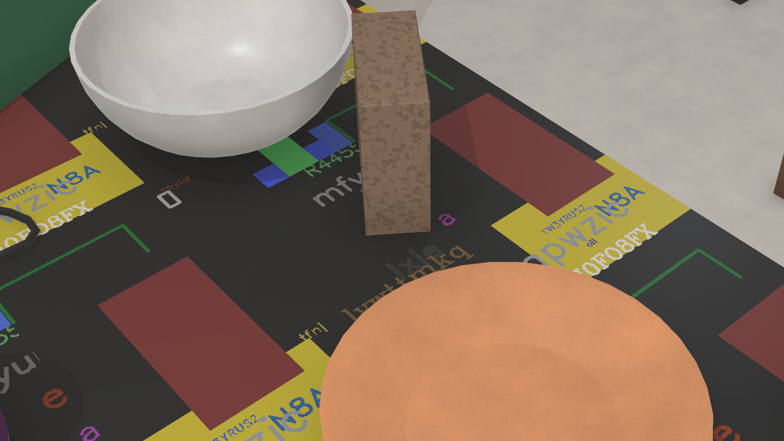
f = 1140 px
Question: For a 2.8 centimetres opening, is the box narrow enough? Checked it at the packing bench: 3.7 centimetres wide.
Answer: No.

